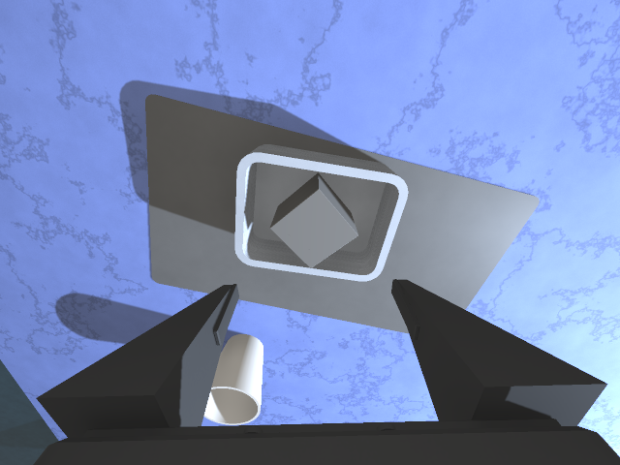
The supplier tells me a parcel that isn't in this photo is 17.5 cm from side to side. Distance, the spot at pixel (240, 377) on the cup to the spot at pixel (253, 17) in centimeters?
Approximately 33.8 cm
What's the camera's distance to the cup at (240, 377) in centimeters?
Approximately 28.3 cm
